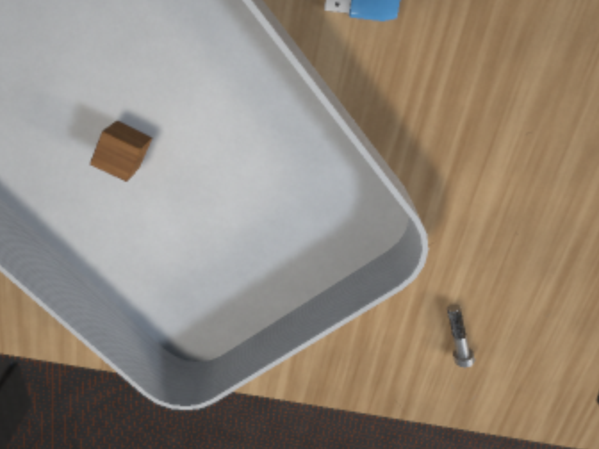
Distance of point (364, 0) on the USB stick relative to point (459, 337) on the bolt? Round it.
About 20 cm.
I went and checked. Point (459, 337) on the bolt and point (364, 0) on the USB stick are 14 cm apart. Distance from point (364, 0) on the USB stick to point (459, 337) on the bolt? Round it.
14 cm.
